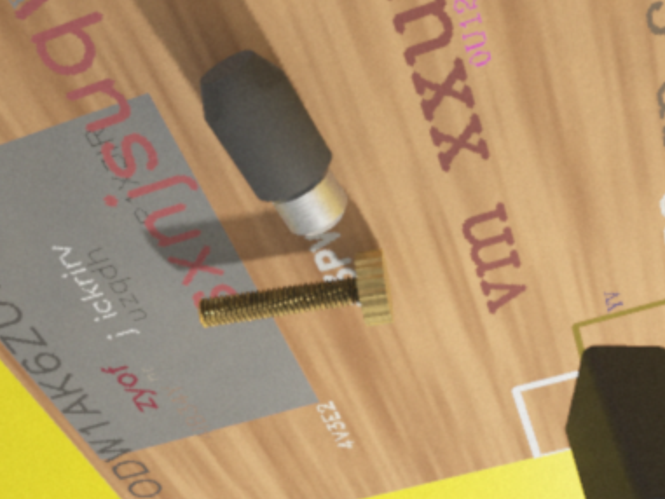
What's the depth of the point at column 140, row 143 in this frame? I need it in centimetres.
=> Maybe 17.6 centimetres.
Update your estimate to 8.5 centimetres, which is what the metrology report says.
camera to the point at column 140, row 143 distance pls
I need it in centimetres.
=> 8.5 centimetres from the camera.
